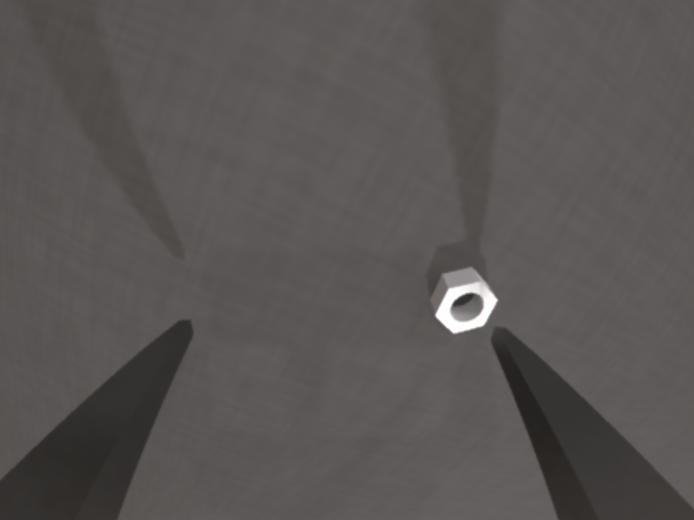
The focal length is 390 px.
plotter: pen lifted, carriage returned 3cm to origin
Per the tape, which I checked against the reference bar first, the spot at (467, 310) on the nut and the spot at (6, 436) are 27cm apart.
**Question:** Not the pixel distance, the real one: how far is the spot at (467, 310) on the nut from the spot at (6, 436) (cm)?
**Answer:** 27

